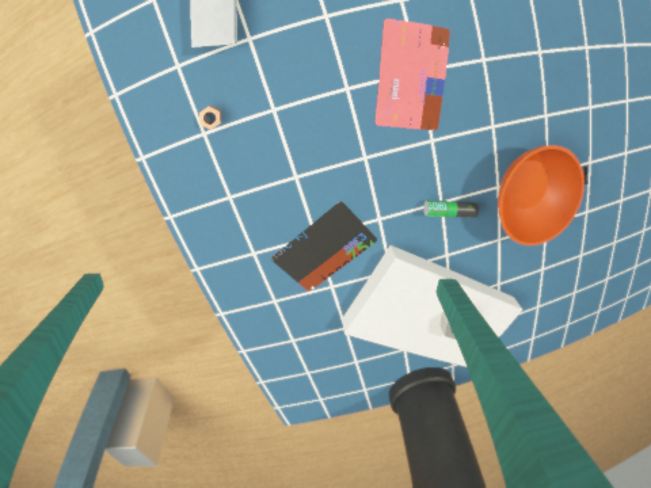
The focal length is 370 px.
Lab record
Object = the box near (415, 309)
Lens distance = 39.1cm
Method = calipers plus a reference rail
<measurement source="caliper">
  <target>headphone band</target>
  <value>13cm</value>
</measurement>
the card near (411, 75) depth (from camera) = 29.2cm
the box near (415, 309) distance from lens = 39.1cm
